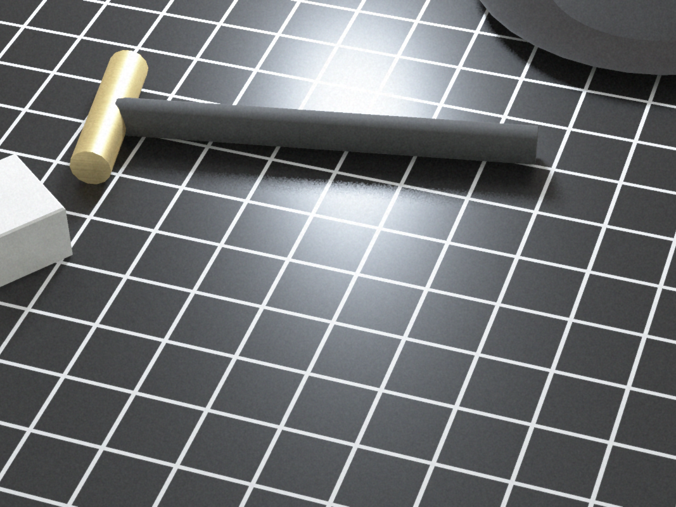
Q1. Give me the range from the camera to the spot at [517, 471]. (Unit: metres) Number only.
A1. 1.023

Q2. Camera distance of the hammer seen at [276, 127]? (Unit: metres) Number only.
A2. 1.221

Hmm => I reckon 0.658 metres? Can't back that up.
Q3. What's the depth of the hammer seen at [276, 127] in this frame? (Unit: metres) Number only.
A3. 1.221

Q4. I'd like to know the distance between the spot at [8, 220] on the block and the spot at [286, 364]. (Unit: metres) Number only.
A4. 0.191

